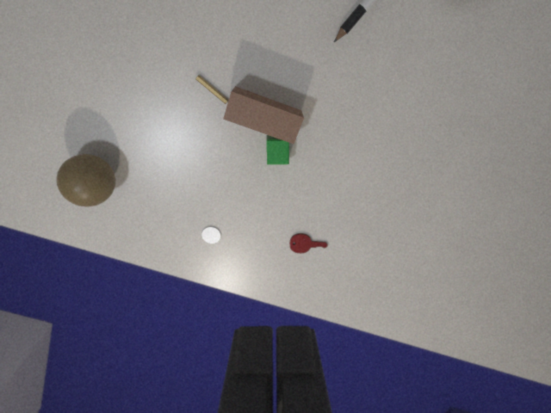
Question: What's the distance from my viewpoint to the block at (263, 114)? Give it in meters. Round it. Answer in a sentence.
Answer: Along the camera's viewing axis, the block at (263, 114) is 0.35 meters out.

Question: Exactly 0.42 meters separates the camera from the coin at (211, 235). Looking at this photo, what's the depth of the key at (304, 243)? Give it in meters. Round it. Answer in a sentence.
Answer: Measured from the camera, the key at (304, 243) is 0.42 meters away.

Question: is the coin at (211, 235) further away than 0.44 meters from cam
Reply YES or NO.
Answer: NO.

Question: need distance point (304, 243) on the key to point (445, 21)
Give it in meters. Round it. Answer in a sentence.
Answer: The segment joining point (304, 243) on the key and point (445, 21) has a length of 0.26 meters.

